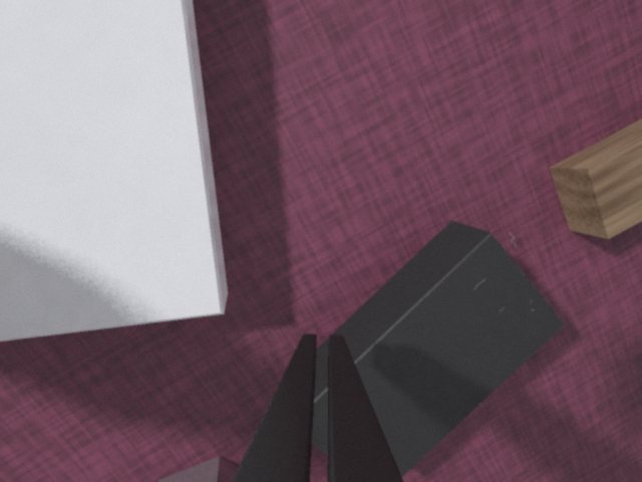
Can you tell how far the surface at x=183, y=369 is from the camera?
136 millimetres

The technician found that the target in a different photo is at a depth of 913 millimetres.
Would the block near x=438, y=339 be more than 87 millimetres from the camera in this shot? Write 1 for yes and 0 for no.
1

